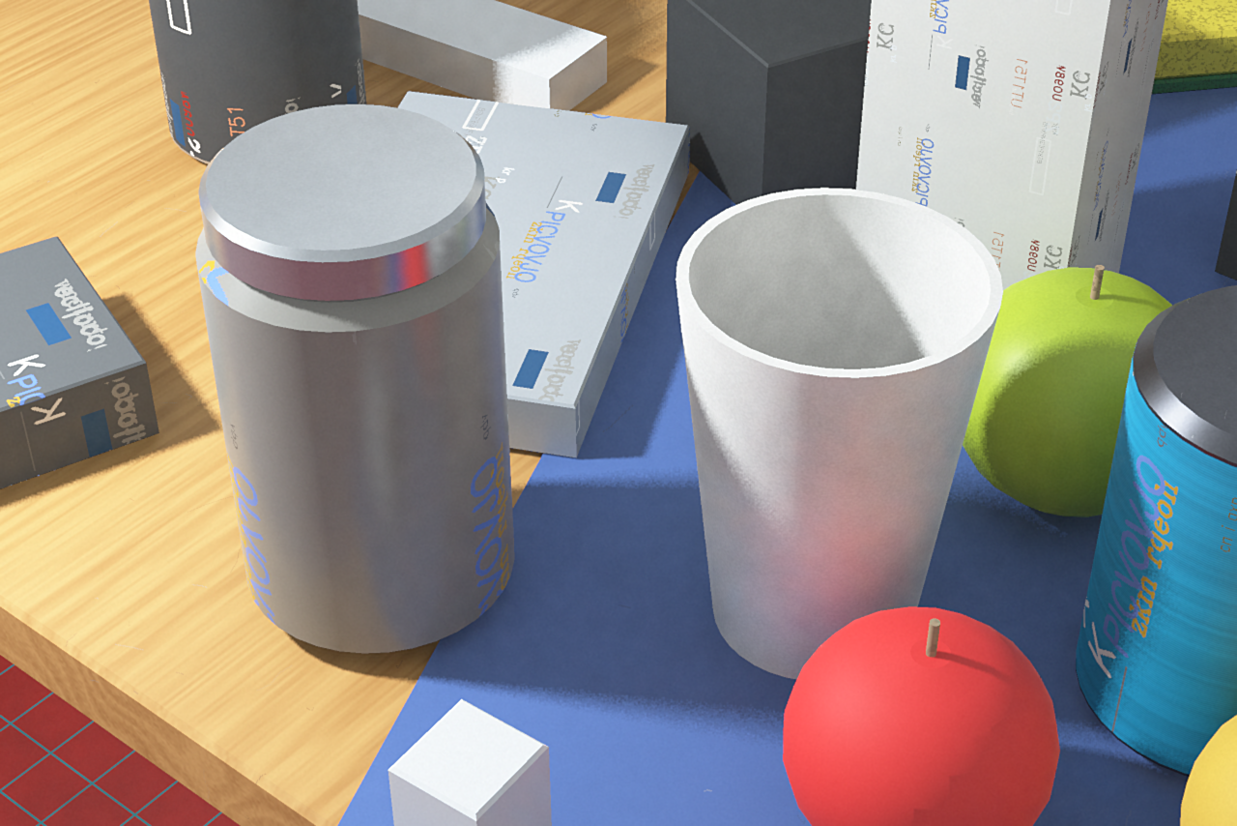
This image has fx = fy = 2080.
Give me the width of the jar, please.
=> approximately 73 mm
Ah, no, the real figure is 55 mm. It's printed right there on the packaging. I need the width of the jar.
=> 55 mm
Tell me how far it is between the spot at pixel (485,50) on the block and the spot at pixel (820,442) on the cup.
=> approximately 258 mm
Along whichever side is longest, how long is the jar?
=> approximately 109 mm
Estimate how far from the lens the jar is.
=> approximately 377 mm
